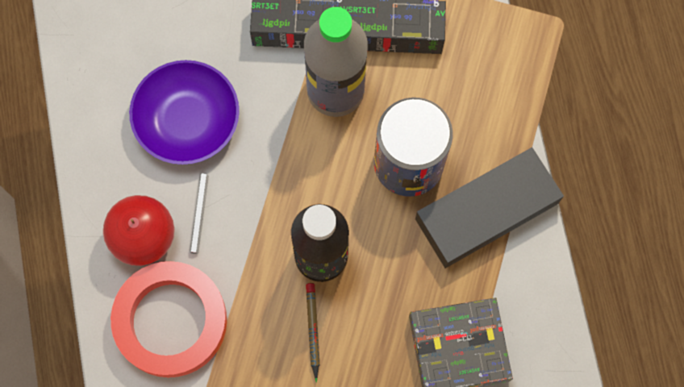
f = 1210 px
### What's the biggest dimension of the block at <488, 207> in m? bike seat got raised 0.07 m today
0.14

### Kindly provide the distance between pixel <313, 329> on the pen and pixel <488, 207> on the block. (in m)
0.22

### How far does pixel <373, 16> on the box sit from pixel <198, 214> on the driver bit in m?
0.28

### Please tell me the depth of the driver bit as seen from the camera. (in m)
1.26

